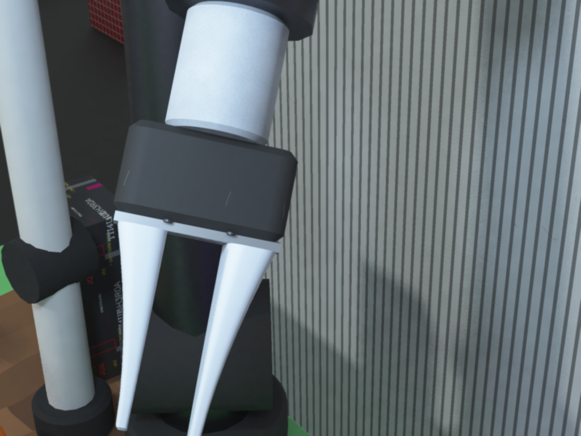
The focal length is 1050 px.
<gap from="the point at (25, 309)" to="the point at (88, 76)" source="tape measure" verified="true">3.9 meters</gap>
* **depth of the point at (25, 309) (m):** 1.443
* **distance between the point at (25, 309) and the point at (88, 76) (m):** 3.9
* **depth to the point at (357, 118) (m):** 1.411
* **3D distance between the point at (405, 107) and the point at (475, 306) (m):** 0.267
